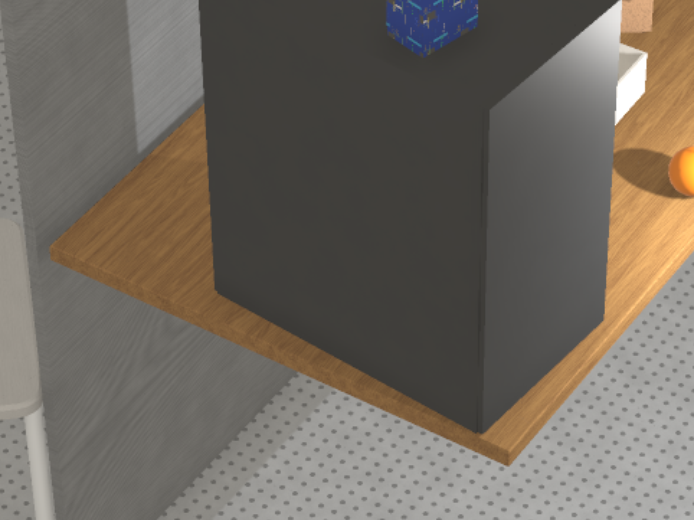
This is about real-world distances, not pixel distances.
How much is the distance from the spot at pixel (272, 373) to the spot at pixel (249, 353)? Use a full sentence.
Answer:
The 3D distance between the spot at pixel (272, 373) and the spot at pixel (249, 353) comes to 12 cm.
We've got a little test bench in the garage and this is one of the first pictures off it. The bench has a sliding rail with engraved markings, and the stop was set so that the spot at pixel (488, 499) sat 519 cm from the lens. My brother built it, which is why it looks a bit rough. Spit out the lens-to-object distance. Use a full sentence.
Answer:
The distance between the lens and the spot at pixel (488, 499) is 519 cm.
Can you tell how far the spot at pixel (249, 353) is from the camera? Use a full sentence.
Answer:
The z-distance from the camera to the spot at pixel (249, 353) is 523 cm.
